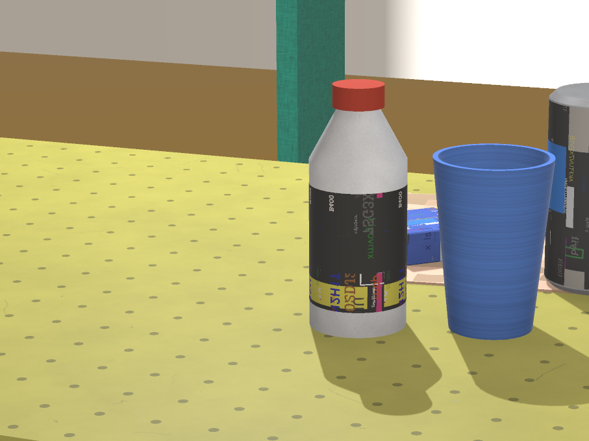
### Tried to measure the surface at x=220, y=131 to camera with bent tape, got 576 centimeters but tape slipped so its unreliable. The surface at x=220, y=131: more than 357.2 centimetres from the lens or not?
yes

